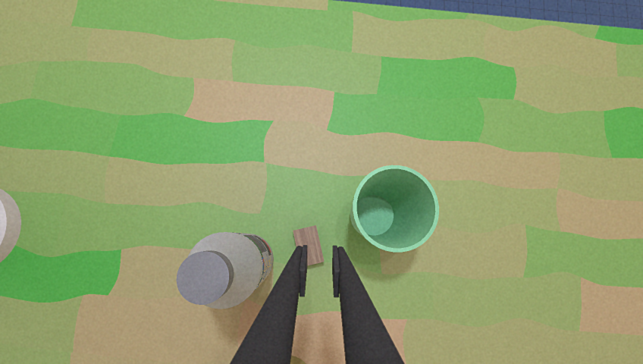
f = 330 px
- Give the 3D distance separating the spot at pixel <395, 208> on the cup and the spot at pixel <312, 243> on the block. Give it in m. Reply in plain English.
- About 0.093 metres.
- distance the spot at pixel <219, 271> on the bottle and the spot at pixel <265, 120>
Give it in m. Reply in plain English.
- Estimated: 0.214 metres.
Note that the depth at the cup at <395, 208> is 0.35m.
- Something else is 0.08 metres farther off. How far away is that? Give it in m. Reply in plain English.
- It works out to 0.43 metres.
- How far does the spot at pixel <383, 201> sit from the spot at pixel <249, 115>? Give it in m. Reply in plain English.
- 0.175 metres
